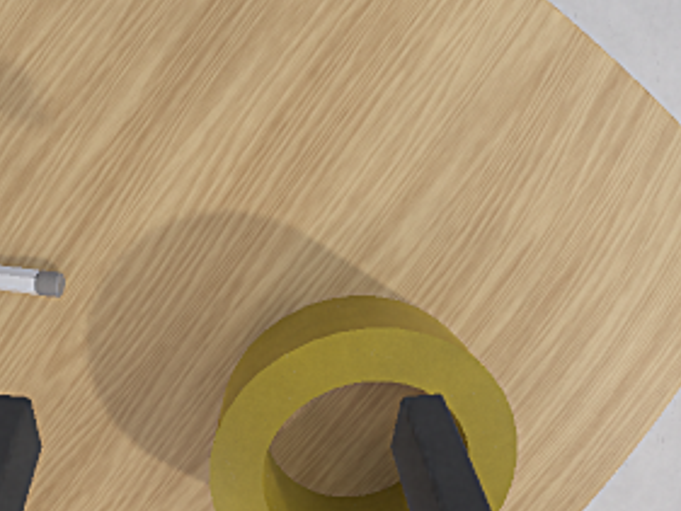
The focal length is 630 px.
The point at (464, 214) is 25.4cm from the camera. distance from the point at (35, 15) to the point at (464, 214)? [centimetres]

19.5 centimeters.

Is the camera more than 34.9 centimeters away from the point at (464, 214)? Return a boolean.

False

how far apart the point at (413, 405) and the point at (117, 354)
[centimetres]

15.5 centimeters.

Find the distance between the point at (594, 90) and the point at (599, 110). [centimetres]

0.8 centimeters.

